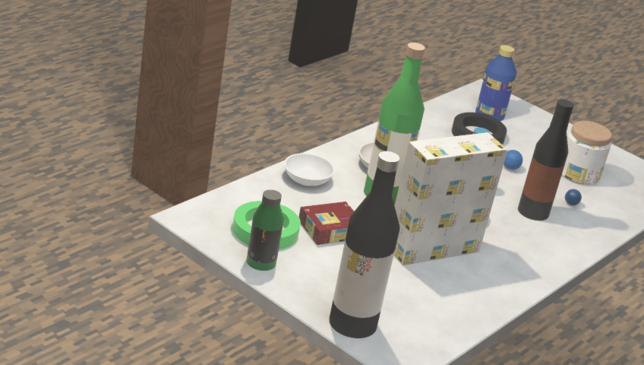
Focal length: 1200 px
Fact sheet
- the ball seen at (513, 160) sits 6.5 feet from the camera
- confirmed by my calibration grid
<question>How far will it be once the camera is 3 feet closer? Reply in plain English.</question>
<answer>That comes to 3.5 feet.</answer>
